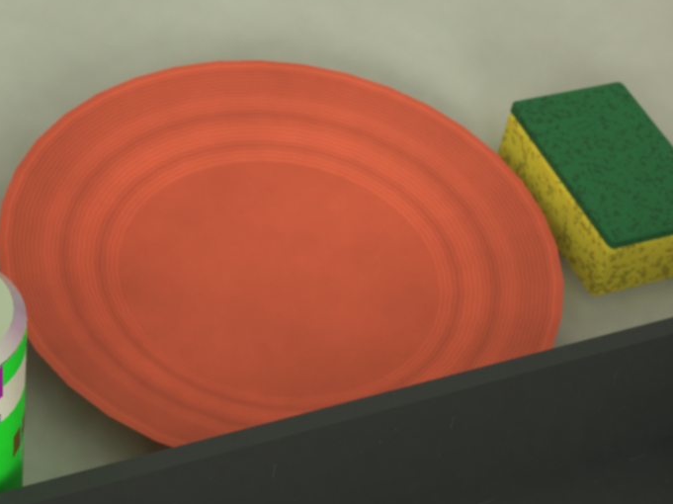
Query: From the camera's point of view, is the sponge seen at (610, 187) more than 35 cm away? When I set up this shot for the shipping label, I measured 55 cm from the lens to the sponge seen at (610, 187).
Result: Yes.
